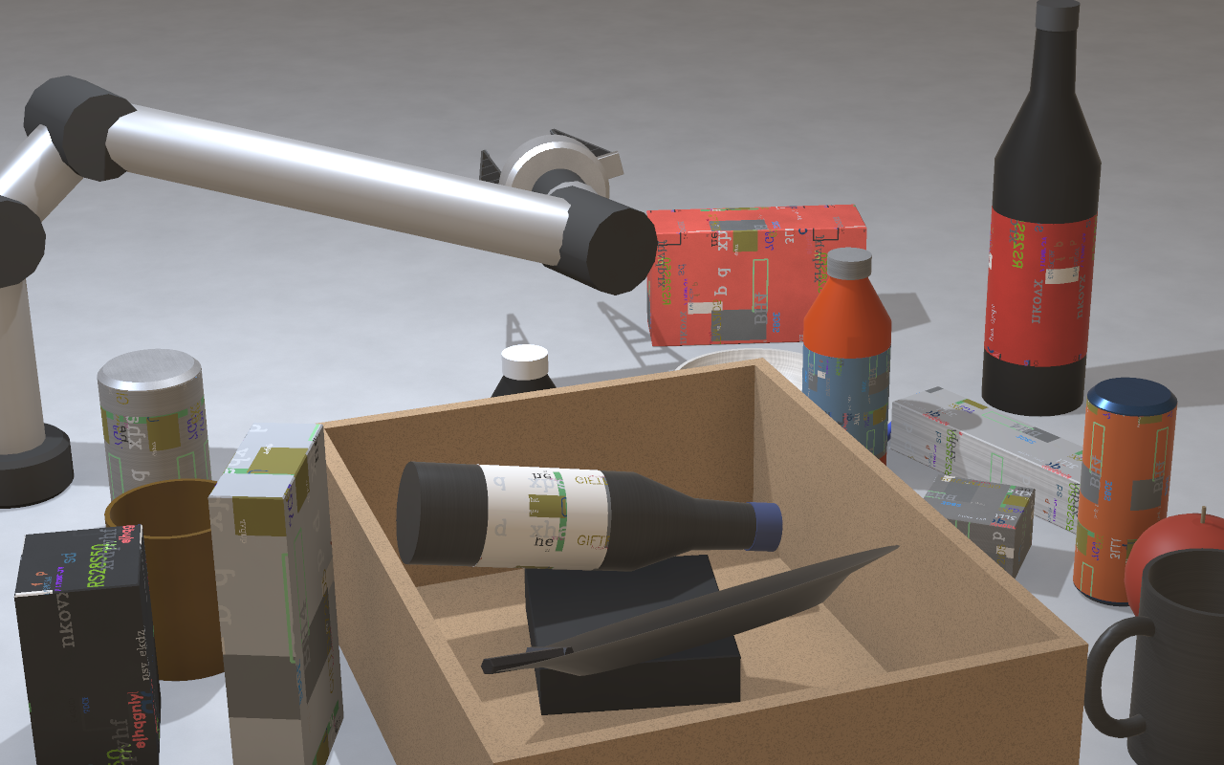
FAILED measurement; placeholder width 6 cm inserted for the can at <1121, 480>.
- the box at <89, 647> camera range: 114 cm.
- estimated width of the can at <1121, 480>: 5 cm.
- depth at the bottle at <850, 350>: 145 cm.
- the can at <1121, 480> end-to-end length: 14 cm.
